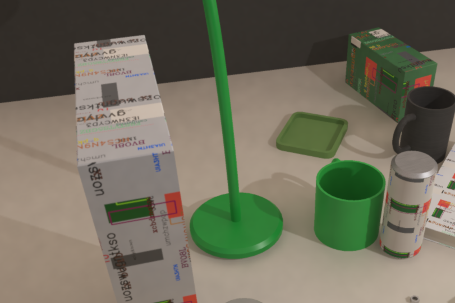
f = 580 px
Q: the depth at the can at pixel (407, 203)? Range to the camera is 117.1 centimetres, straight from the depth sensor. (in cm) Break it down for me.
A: Distance = 117.1 cm (your figure)
No estimate is needed, so the answer is 117.1 cm.
